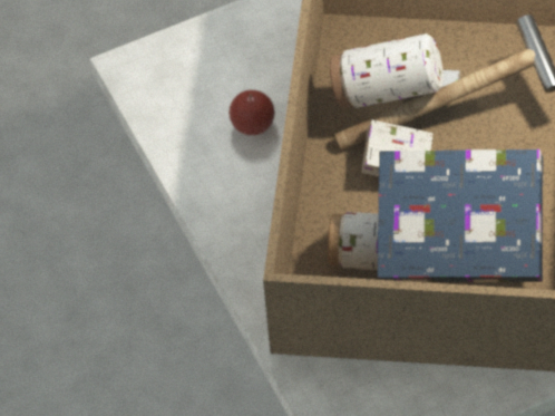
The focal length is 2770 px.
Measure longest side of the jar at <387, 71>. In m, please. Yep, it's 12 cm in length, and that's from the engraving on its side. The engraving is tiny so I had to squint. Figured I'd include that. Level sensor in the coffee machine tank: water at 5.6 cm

It's 0.12m long.

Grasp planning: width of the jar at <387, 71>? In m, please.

0.06m

